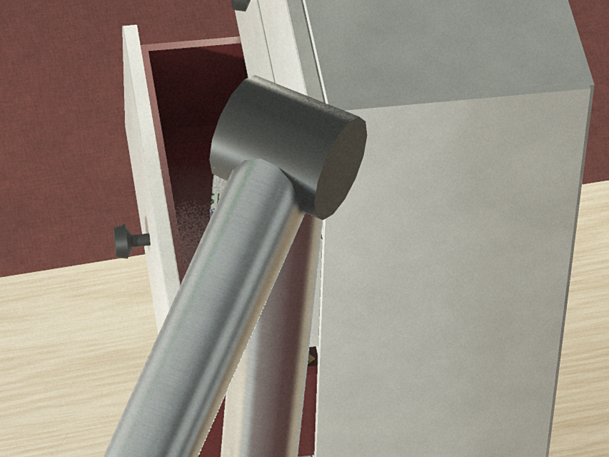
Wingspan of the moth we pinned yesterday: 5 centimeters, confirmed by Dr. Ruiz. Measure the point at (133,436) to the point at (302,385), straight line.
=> 23 centimeters
